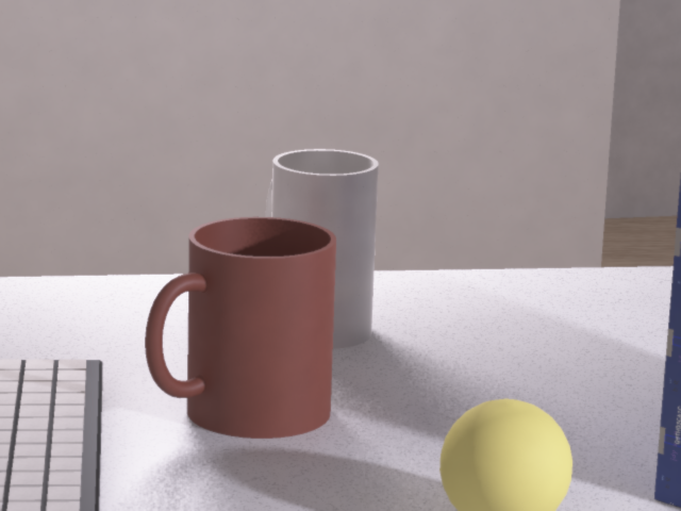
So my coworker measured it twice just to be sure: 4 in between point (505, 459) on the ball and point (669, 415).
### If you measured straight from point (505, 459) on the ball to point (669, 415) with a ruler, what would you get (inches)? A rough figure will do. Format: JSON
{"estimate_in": 4}

